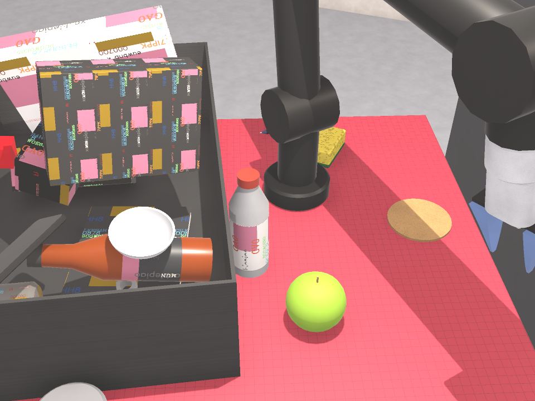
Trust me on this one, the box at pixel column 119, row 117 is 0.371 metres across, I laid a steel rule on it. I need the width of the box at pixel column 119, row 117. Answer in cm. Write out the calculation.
Actual size = 37.1 cm (your figure)
There's nothing to calculate: the width is 37.1 cm.
